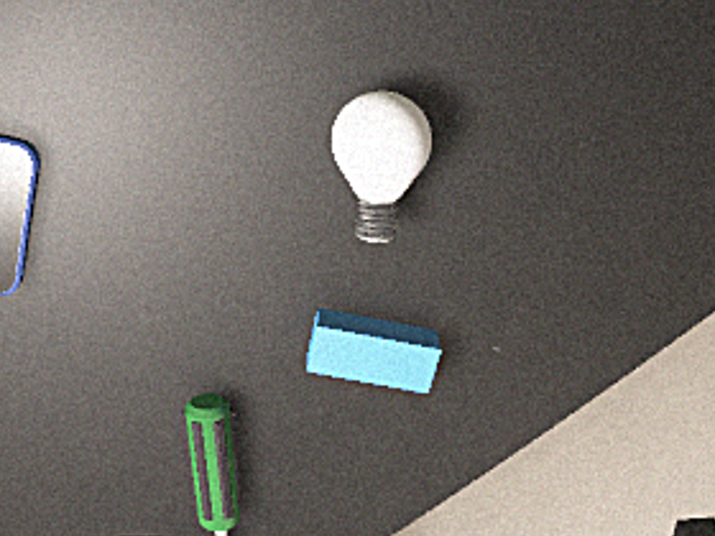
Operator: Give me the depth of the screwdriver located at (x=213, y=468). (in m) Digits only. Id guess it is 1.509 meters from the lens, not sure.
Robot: 0.371
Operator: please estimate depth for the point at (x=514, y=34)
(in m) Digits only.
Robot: 0.319
